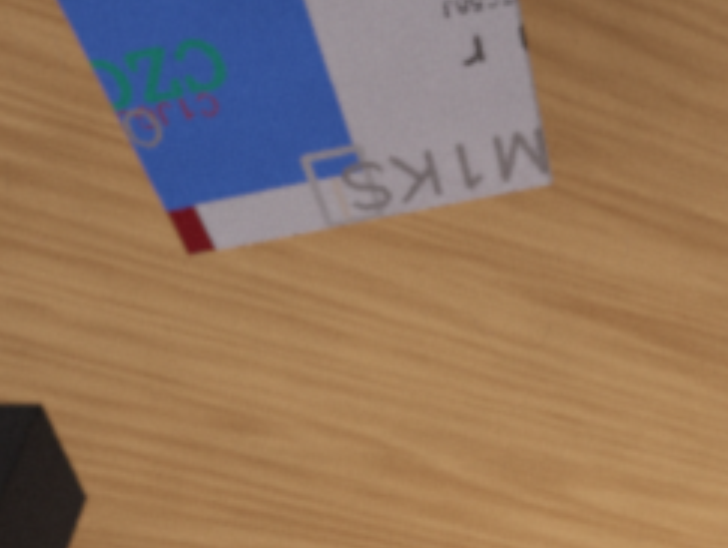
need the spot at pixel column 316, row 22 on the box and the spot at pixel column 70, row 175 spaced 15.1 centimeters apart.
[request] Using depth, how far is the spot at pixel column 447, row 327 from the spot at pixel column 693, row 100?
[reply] Approximately 12.3 centimeters
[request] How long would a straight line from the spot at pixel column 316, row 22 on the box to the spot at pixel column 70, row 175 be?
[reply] Approximately 15.8 centimeters
